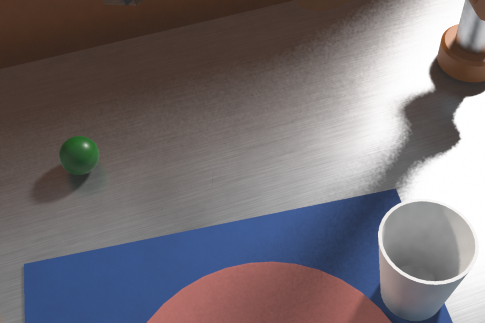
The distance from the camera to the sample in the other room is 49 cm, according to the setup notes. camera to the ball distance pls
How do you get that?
Physical span ≈ 4.1 cm
Edge pixels: (59, 155), (98, 155)
Span in pixels = 98 - 59 = 39 px
Focal length ≈ 700 px
Depth = focal length × physical span / span in pixels = 700 × 4.1 / 39 = 73.6 cm
